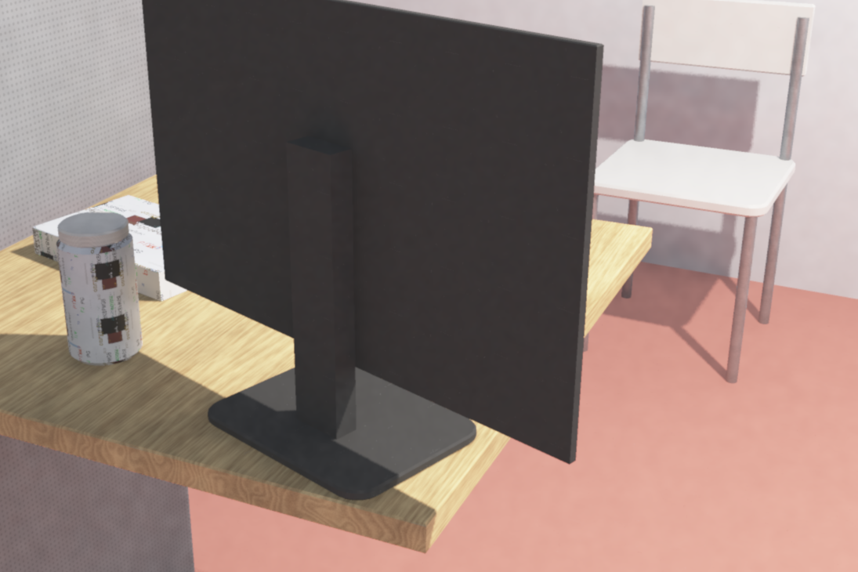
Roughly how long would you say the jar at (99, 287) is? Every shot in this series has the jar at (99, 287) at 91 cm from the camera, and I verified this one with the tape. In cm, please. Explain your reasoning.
Distance from the camera ≈ 91.0 cm (your figure)
Edges: (91, 211), (106, 364)
Span in pixels = √((106 − 91)² + (364 − 211)²) = 154 px
Focal length ≈ 1210 px
Actual span = distance from the camera × span in pixels / focal length = 91.0 × 154 / 1210 = 11.6 cm
